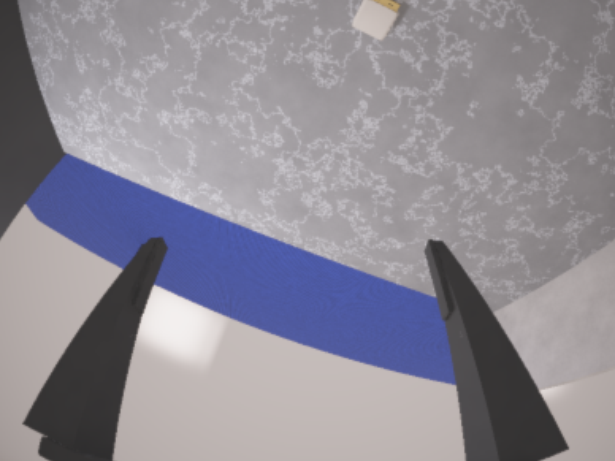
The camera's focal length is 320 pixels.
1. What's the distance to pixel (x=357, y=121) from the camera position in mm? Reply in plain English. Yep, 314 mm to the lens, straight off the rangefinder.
The camera is 314 mm from pixel (x=357, y=121).
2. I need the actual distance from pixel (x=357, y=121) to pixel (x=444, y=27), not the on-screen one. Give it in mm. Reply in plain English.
I get 134 mm.
